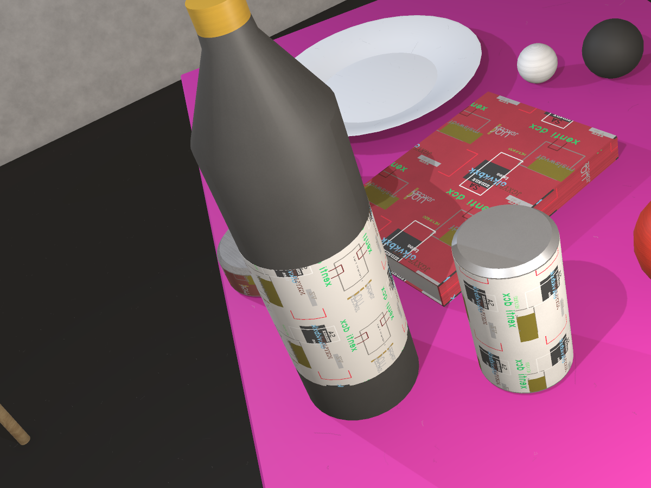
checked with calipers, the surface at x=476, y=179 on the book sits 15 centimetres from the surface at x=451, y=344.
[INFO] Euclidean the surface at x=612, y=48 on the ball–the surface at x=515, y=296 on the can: 34 centimetres
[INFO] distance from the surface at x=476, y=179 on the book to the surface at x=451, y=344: 15 centimetres
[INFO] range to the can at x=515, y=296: 43 centimetres
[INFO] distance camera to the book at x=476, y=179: 62 centimetres
